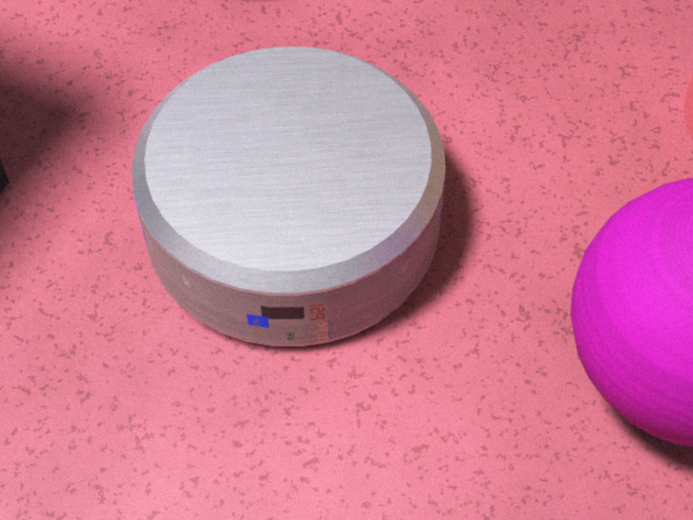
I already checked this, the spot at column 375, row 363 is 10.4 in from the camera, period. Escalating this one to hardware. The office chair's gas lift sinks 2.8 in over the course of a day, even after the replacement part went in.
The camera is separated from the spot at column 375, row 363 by 10.4 in.
